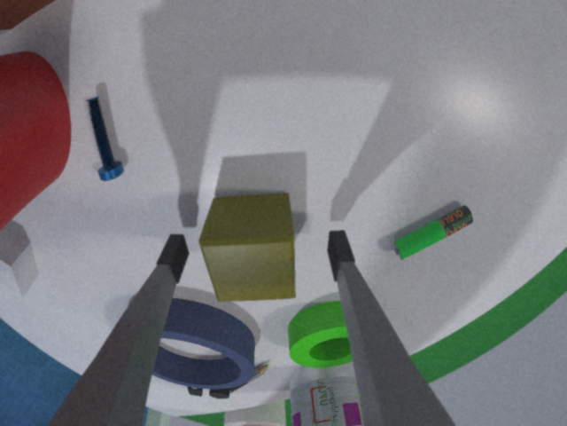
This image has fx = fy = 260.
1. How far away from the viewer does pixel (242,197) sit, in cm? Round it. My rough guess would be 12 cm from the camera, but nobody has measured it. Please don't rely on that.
11
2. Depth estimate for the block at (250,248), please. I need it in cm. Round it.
8
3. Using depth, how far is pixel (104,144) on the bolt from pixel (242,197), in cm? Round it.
6
